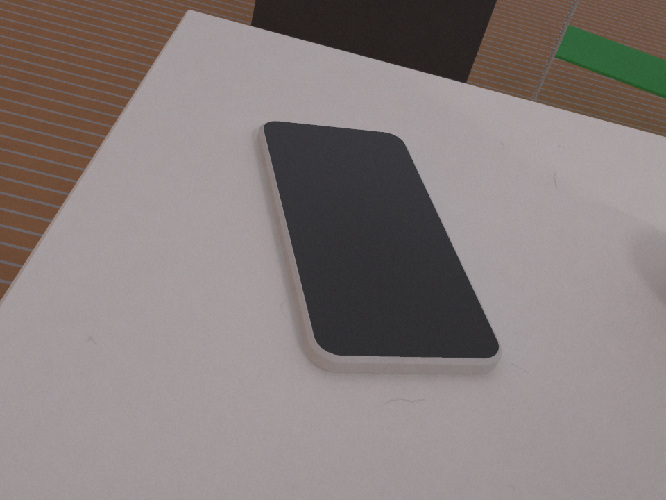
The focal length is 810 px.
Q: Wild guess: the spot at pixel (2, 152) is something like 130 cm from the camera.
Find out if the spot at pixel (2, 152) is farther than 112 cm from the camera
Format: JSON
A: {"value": true}
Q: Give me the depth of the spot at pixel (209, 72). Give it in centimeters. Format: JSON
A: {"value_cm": 44}
